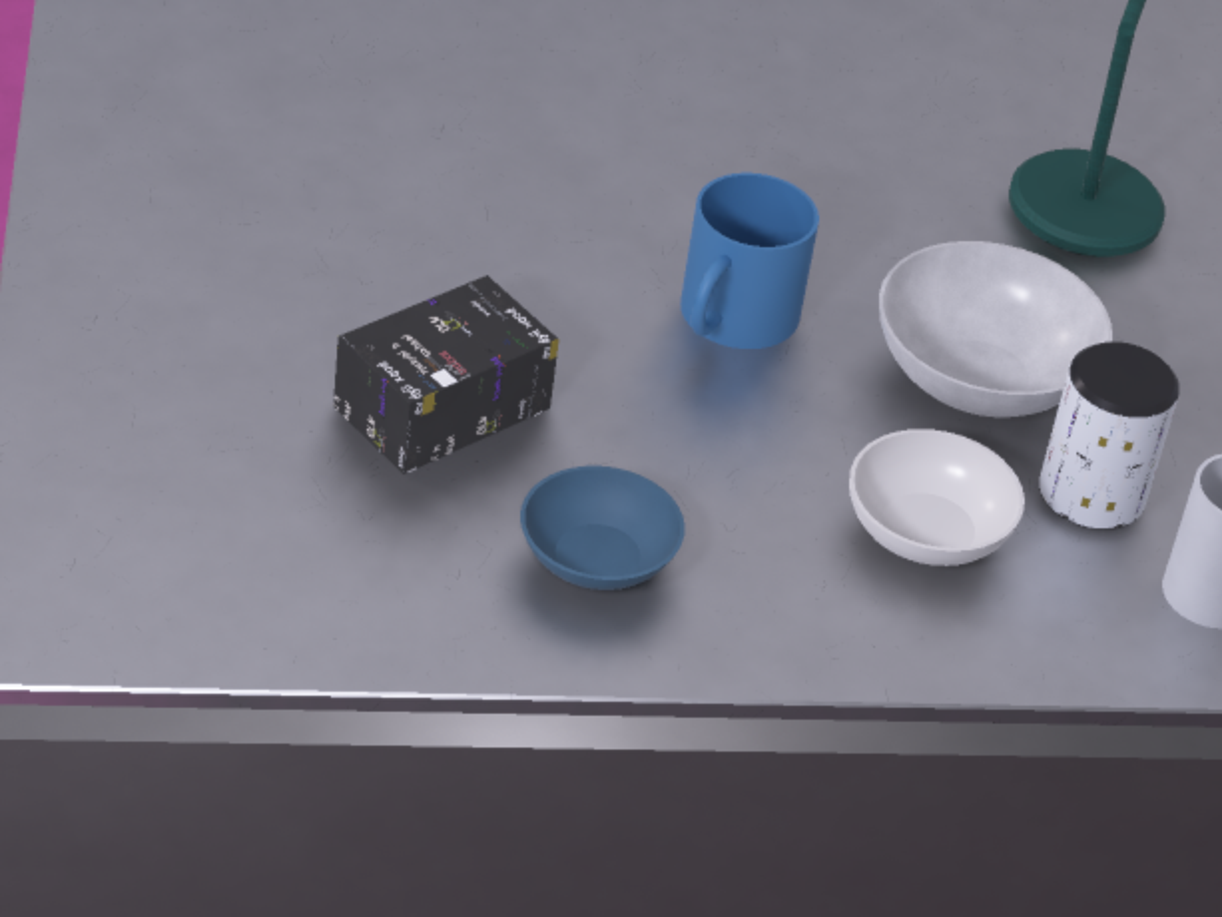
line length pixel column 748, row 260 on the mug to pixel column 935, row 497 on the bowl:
21cm.
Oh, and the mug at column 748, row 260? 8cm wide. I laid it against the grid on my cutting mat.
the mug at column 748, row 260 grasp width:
8cm.
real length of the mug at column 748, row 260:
12cm.
